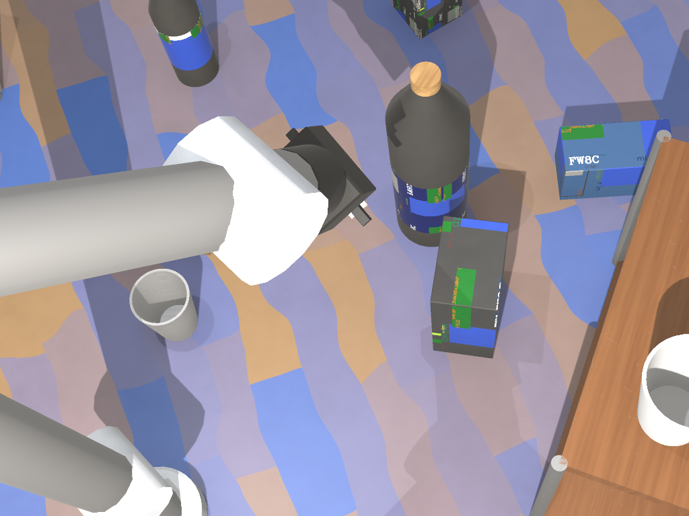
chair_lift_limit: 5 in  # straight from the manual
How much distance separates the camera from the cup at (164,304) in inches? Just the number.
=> 48.8
